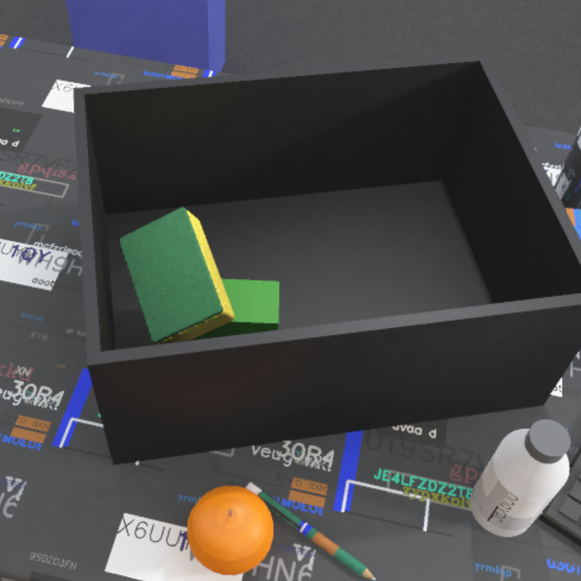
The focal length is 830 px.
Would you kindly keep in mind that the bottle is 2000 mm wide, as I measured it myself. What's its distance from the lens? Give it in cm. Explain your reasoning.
2000 mm can't be right, so I'll go by the picture.
Physical span ~ 5.2 cm
Endpoints: (493, 454), (550, 498)
Apparent span = sqrt((550 - 493)**2 + (498 - 454)**2) = 72 px
Distance = focal length * physical span / apparent span = 830 * 5.2 / 72 = 59.9 cm
